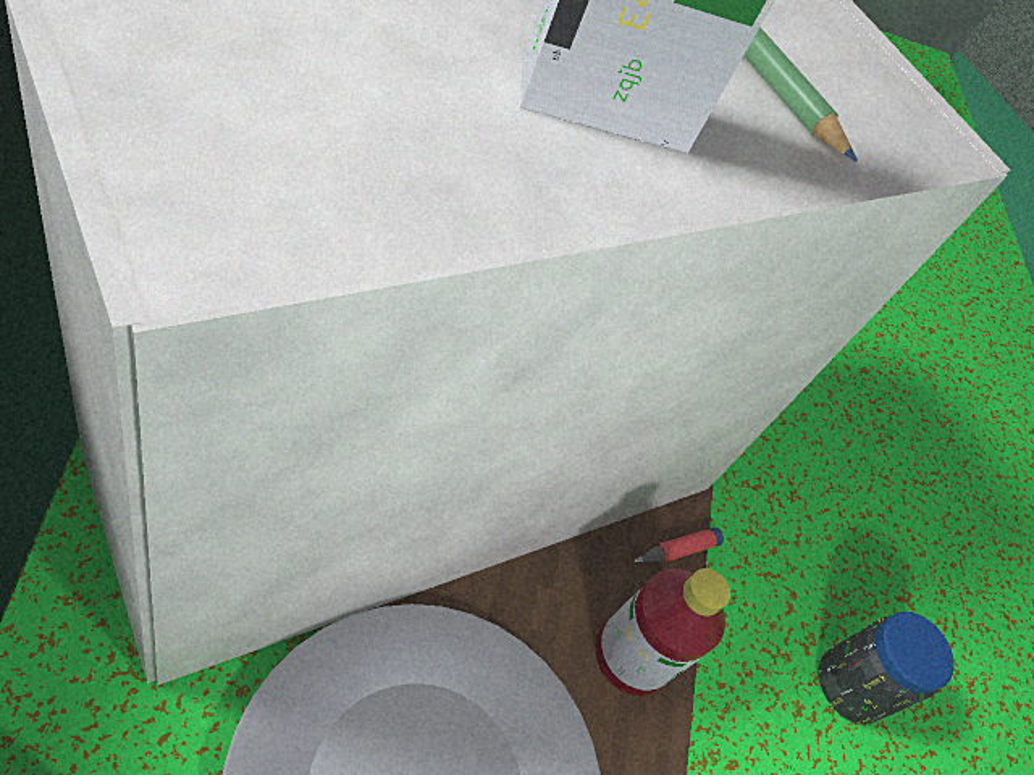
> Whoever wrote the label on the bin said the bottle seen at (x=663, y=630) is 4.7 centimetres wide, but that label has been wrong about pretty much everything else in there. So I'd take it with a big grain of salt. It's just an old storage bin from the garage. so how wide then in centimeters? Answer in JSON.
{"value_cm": 6.2}
